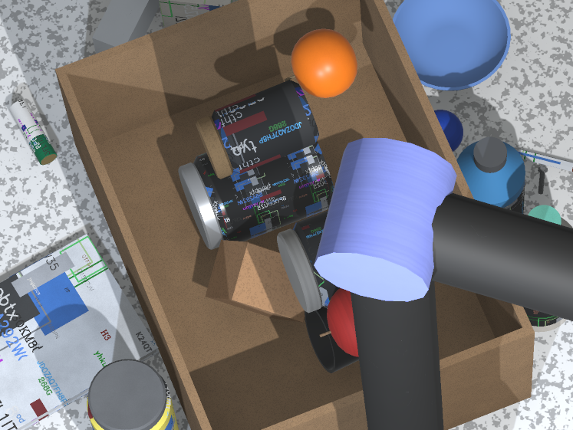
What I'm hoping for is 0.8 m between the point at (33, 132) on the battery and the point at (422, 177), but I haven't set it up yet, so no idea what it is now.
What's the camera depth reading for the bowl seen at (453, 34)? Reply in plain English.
The camera is separated from the bowl seen at (453, 34) by 3.2 m.
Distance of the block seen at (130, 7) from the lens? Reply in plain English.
Seen from the camera, the block seen at (130, 7) lies at a depth of 3.2 m.
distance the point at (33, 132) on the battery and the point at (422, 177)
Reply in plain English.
Measured point to point, the point at (33, 132) on the battery and the point at (422, 177) are 0.9 m apart.
